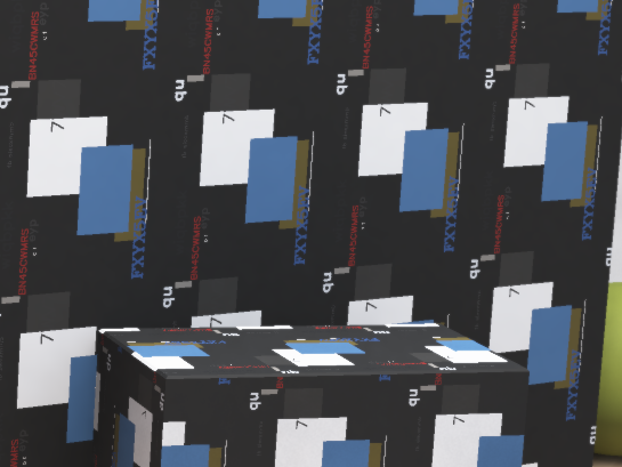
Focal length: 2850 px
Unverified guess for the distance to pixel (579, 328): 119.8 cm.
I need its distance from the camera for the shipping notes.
103.6 cm
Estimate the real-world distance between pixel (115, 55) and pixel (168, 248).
6.7 cm
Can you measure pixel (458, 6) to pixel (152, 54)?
12.9 cm
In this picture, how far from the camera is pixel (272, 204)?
93.4 cm
